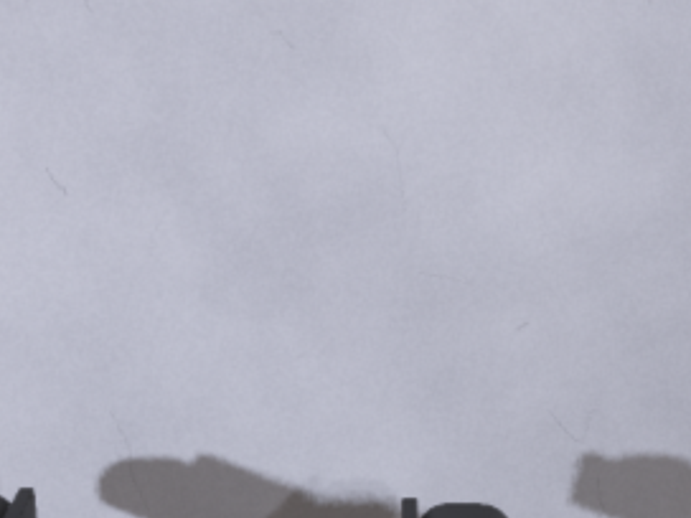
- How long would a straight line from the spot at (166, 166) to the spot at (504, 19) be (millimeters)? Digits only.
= 61
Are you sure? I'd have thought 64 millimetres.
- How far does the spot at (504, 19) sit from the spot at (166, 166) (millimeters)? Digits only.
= 61
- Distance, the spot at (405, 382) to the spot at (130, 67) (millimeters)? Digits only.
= 70
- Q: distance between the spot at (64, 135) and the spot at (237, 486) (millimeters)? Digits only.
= 66
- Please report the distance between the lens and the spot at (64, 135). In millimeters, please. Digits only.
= 191
